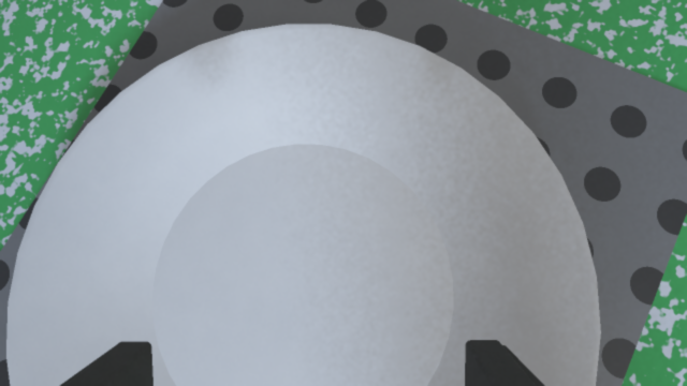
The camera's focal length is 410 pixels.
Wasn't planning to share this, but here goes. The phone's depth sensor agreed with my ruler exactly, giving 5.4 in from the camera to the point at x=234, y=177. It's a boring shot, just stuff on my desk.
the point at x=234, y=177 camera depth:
5.4 in
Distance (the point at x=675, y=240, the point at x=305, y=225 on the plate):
4.5 in
